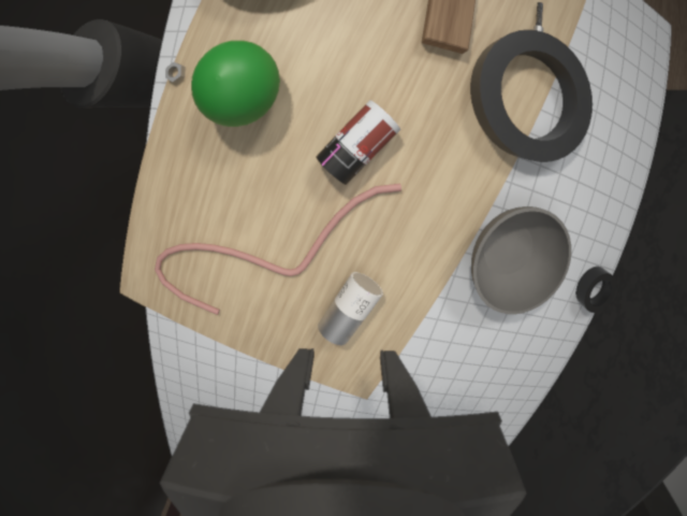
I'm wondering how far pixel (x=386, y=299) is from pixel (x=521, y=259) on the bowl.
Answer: Taking depth into account, pixel (x=521, y=259) on the bowl and pixel (x=386, y=299) are 5.4 in apart.
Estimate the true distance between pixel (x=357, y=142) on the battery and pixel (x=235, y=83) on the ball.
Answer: Straight-line distance, pixel (x=357, y=142) on the battery to pixel (x=235, y=83) on the ball: 3.7 in.
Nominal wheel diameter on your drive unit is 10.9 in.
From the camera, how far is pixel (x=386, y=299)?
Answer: The depth of pixel (x=386, y=299) is 12.4 in.
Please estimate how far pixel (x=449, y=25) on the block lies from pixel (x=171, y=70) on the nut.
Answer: A string stretched from pixel (x=449, y=25) on the block to pixel (x=171, y=70) on the nut would measure 9.2 in.
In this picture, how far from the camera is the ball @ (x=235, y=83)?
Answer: The camera is separated from the ball @ (x=235, y=83) by 7.4 in.
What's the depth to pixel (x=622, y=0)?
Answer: Pixel (x=622, y=0) is at a depth of 7.2 in.
